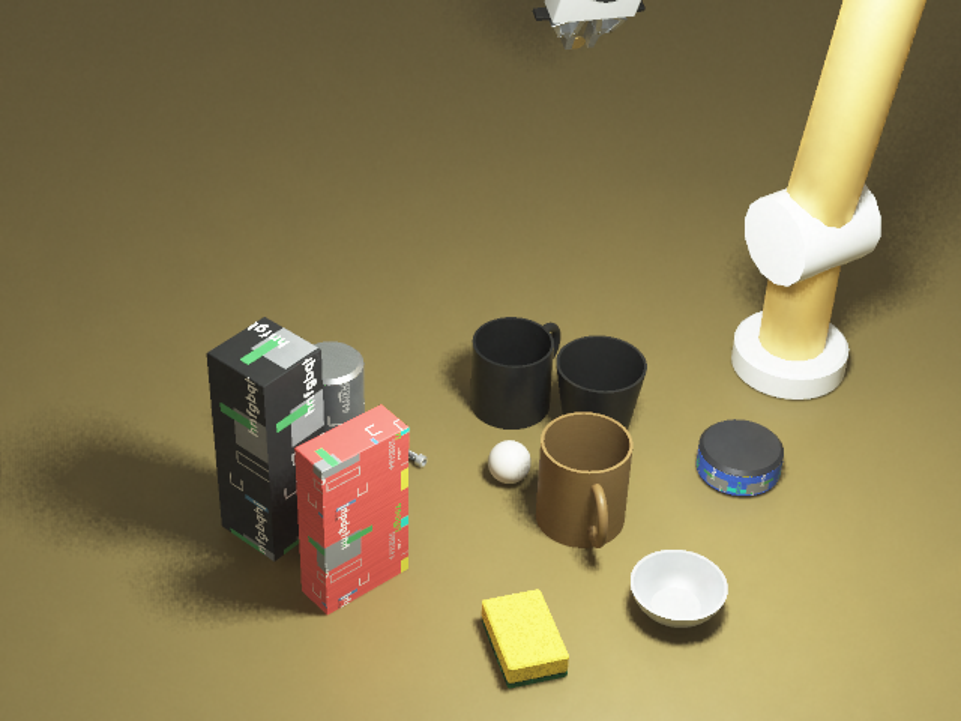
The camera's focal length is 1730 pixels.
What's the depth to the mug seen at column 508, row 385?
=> 1.76m
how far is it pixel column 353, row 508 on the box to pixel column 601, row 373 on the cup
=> 0.37m
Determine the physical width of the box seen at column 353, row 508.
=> 0.1m
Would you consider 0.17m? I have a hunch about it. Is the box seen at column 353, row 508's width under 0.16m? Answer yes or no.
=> Yes
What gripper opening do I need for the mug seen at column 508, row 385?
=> 0.08m
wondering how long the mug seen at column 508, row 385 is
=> 0.12m
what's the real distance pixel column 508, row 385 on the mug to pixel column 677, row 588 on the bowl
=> 0.28m
